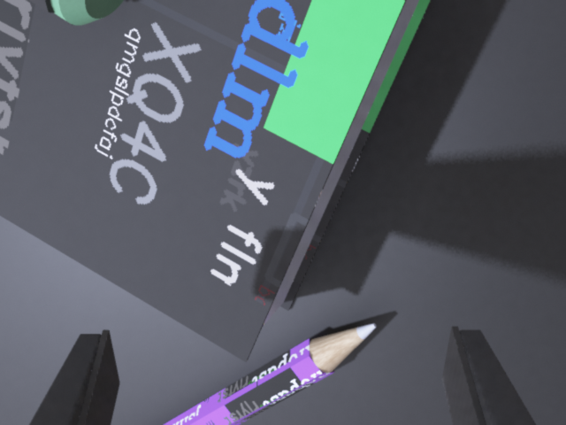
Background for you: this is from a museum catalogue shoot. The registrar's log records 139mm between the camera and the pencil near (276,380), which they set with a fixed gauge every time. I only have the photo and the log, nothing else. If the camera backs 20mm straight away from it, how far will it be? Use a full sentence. That comes to 159mm.
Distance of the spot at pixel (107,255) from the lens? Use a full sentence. The range from the camera to the spot at pixel (107,255) is 128mm.
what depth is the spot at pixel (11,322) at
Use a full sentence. The range from the camera to the spot at pixel (11,322) is 173mm.
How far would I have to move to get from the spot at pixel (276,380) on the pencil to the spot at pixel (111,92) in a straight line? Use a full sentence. The segment joining the spot at pixel (276,380) on the pencil and the spot at pixel (111,92) has a length of 62mm.
